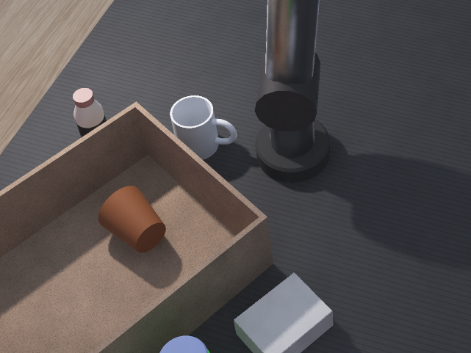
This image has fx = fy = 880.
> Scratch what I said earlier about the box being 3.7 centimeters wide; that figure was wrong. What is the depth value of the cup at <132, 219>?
Somewhere near 125.7 centimeters.
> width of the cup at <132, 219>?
Roughly 6.4 centimeters.
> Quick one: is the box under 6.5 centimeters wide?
No.
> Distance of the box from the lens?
Its depth is about 117.1 centimeters.
